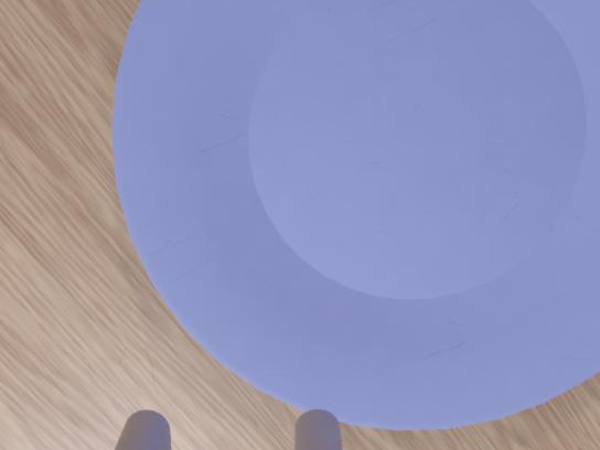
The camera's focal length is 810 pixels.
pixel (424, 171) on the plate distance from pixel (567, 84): 6.2 centimetres
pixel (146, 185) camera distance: 29.8 centimetres
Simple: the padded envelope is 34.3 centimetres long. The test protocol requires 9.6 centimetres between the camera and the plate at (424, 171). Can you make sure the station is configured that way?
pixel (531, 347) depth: 32.2 centimetres
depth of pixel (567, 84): 30.6 centimetres
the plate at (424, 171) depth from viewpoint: 31.4 centimetres
